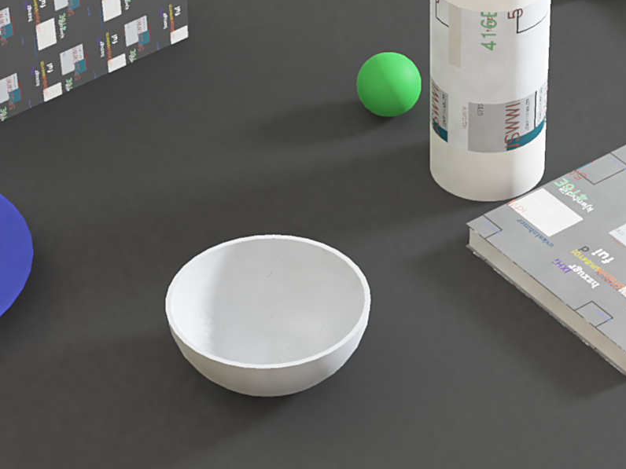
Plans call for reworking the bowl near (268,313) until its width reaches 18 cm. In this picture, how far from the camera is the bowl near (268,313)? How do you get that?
Real span: about 12.0 cm
Edge pixels: (167, 315), (367, 315)
Span in the image = 367 - 167 = 200 px
Focal length: about 2580 px
Depth = focal length * real span / span in the image = 2580 * 12.0 / 200 = 154.8 cm
